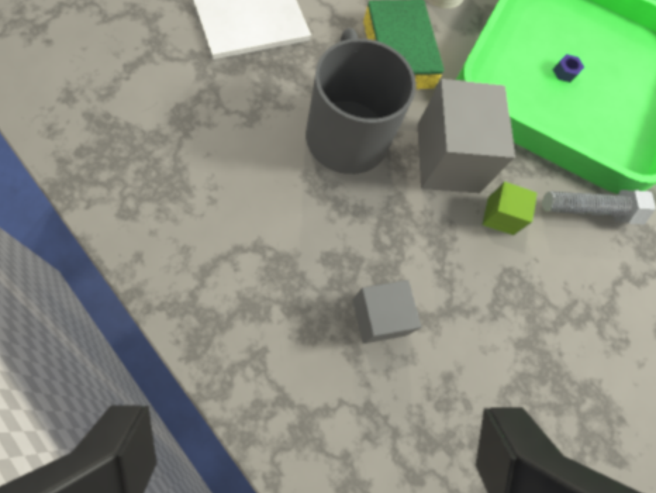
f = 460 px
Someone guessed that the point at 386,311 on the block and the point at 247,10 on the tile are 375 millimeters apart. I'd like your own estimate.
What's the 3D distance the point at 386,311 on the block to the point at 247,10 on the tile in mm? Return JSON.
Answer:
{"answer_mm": 359}
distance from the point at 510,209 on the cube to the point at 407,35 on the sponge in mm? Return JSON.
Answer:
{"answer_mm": 212}
